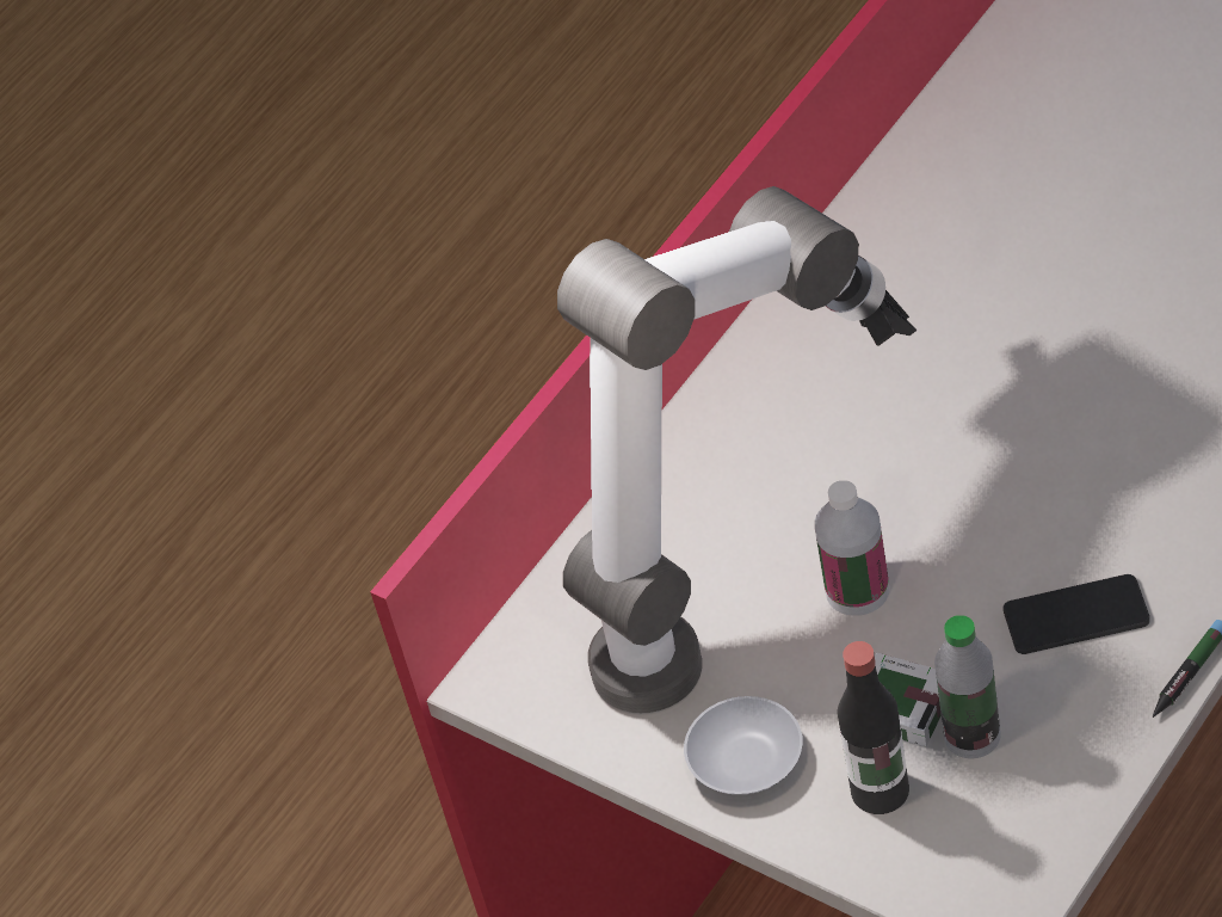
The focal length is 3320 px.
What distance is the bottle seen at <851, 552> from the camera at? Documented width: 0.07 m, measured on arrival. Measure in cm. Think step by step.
Actual size ≈ 7.0 cm (as stated)
Opposite edges: (819, 552), (882, 543)
Size in pixels = √((882 − 819)² + (552 − 543)²) = 64 px
Depth = focal length × actual size ÷ size in pixels = 3320 × 7.0 ÷ 64 = 363.1 cm
